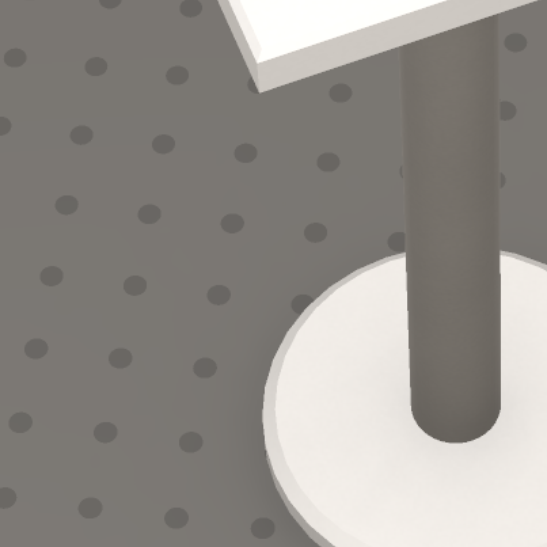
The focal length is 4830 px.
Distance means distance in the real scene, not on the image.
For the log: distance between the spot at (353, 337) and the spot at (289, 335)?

10 mm

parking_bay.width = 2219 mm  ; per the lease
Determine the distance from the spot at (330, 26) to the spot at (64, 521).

203 mm

